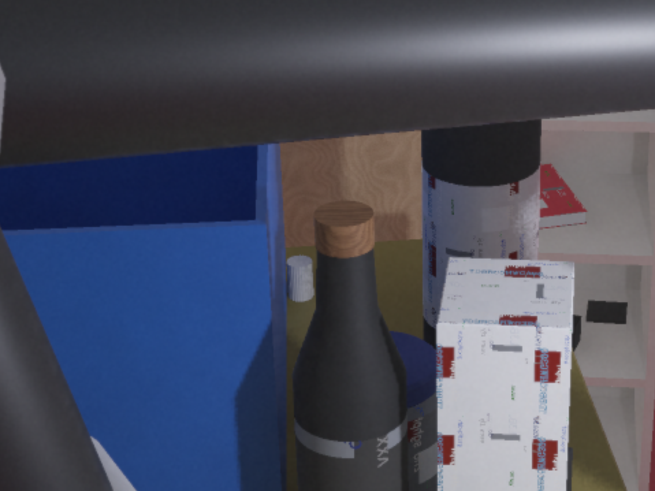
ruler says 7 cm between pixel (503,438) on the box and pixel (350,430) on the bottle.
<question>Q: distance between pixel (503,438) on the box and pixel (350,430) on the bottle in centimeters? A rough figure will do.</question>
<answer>The straight-line distance between pixel (503,438) on the box and pixel (350,430) on the bottle is 7 cm.</answer>
